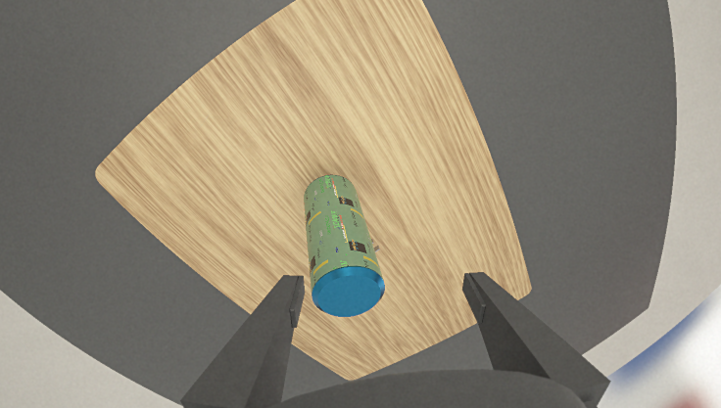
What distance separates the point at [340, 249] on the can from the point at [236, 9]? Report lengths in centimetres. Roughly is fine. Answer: about 21cm
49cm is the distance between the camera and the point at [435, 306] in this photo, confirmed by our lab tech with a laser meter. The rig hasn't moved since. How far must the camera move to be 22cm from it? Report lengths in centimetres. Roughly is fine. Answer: 27cm
